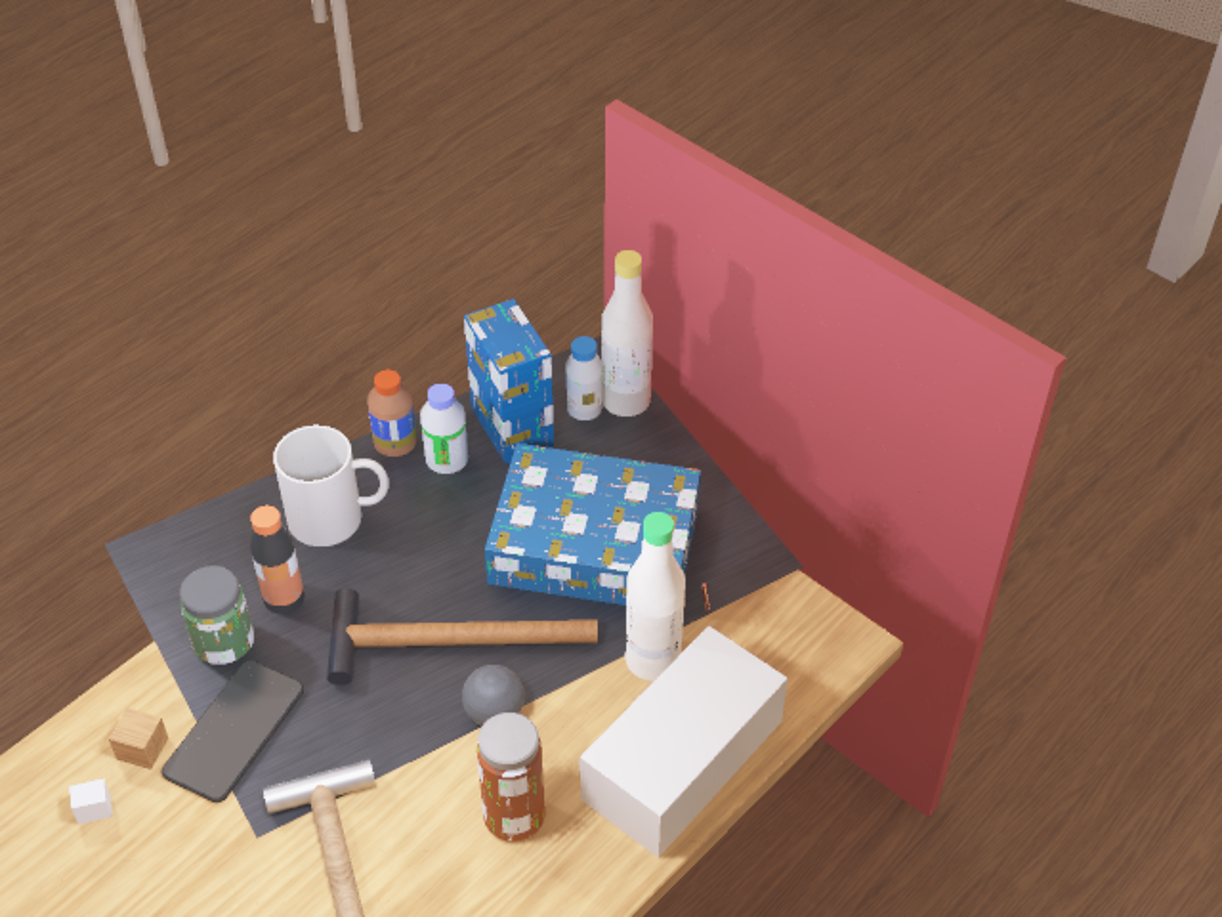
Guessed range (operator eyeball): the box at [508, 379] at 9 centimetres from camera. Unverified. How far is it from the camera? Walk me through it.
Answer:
Physical size ≈ 16.3 cm
Edges: (504, 303), (516, 442)
Size in the image = √((516 - 504)² + (442 - 303)²) = 140 px
Focal length ≈ 1730 px
Depth = focal length × physical size / size in the image = 1730 × 16.3 / 140 = 201.4 cm
